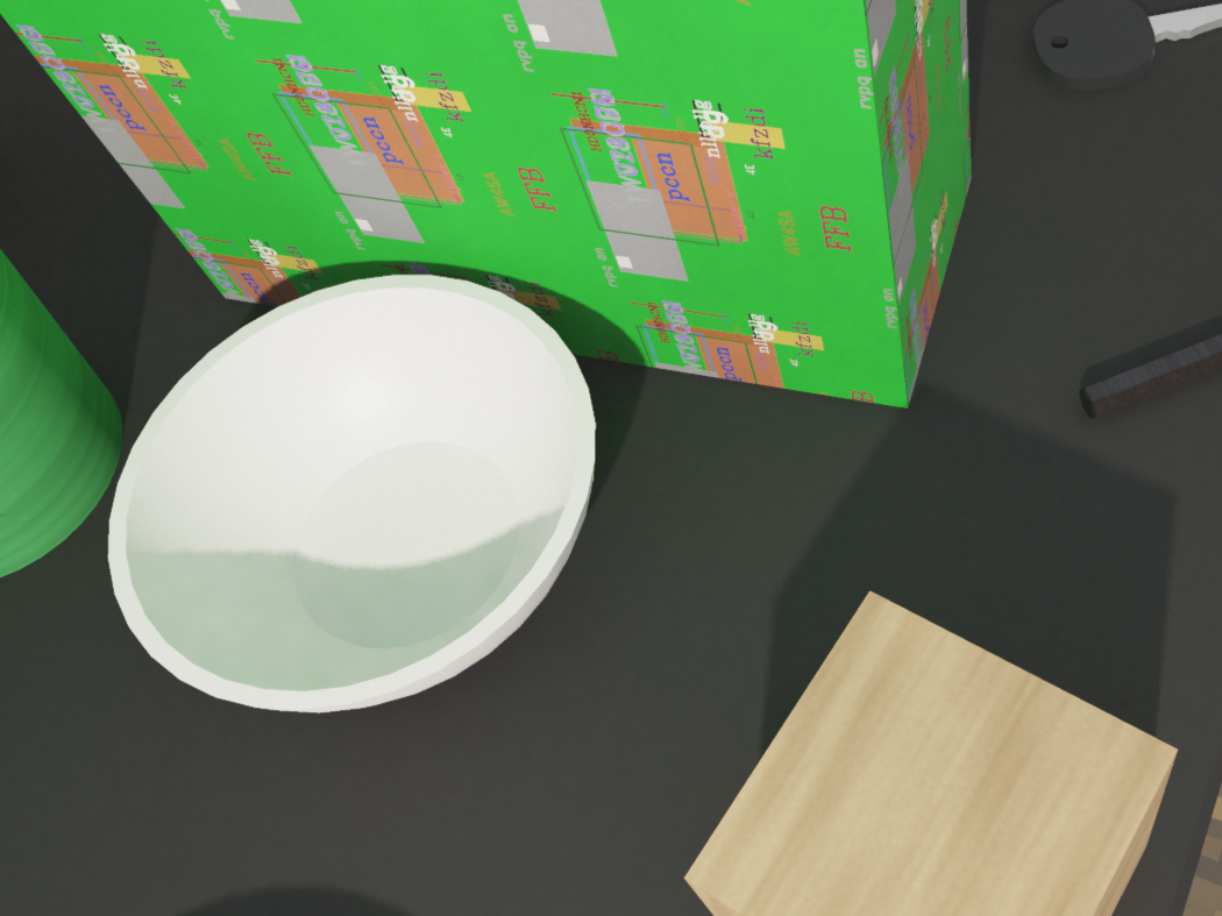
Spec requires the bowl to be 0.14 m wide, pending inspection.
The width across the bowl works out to 0.084 m.
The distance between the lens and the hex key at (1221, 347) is 0.254 m.
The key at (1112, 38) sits 0.301 m from the camera.
